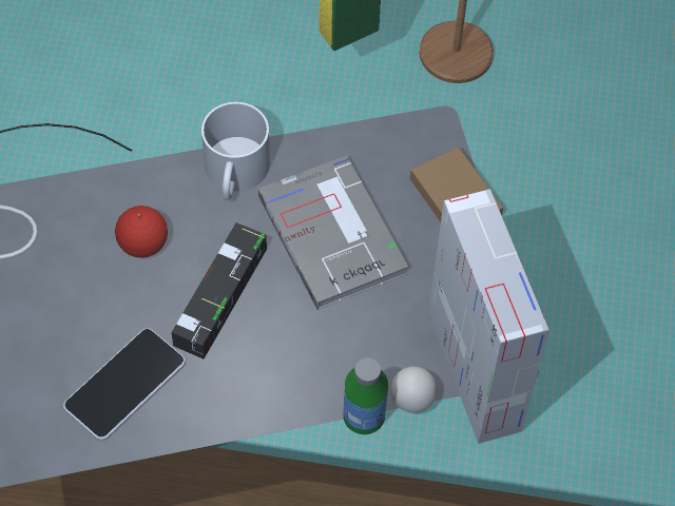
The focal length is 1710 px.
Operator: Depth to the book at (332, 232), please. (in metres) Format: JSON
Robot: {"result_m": 2.22}
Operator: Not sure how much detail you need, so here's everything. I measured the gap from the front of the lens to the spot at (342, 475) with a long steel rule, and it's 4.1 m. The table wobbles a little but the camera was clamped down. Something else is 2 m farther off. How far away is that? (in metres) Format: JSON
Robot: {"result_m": 6.1}
